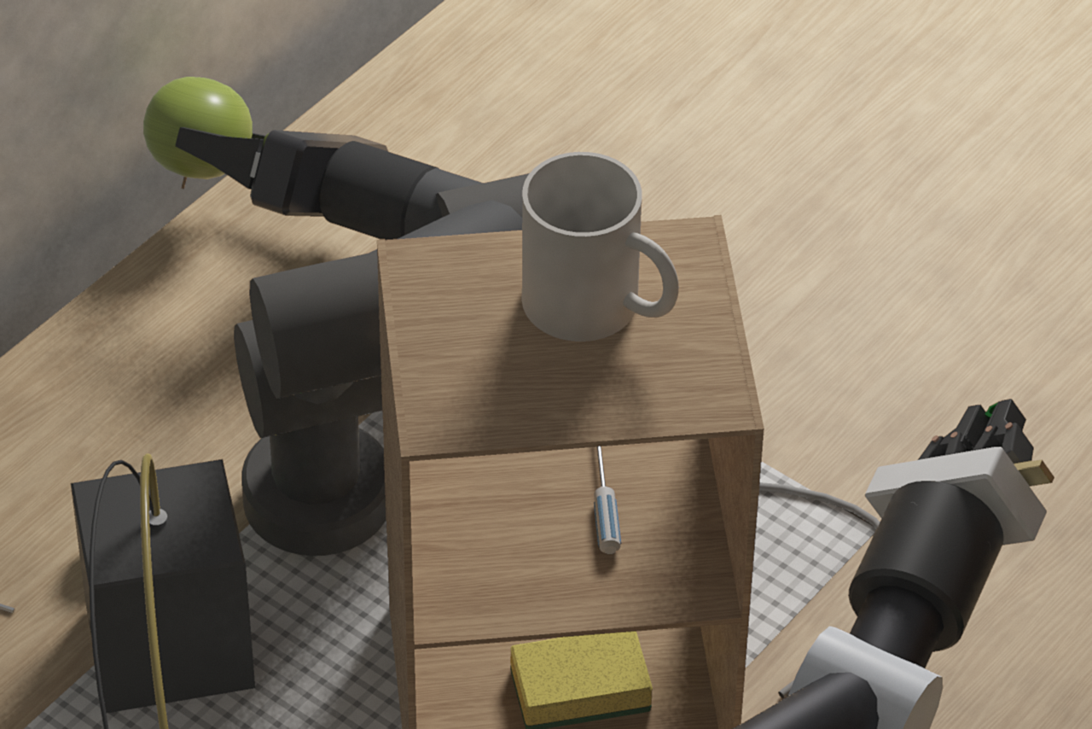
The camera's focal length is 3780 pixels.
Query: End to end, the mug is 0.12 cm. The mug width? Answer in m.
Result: 0.08 meters
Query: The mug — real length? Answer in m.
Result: About 0.12 meters, going by the photo. Is 0.12 cm a typo?
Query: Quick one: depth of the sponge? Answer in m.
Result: 2.64 meters
